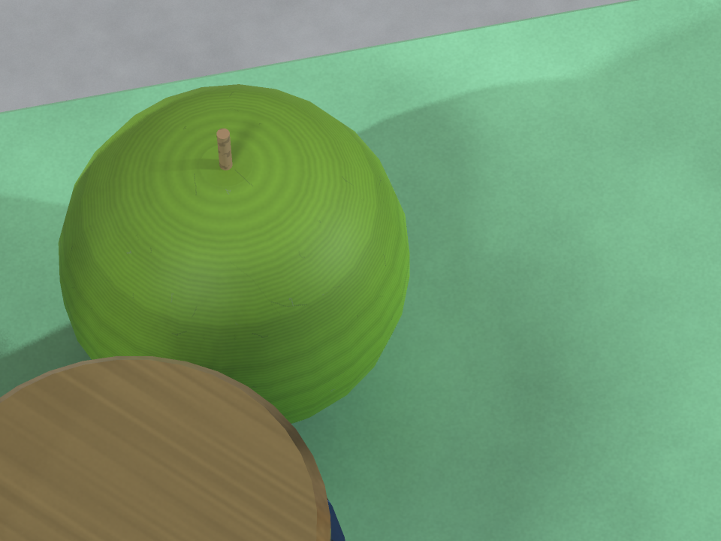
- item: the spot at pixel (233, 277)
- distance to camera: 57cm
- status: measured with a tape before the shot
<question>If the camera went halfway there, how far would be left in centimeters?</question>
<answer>28.5</answer>
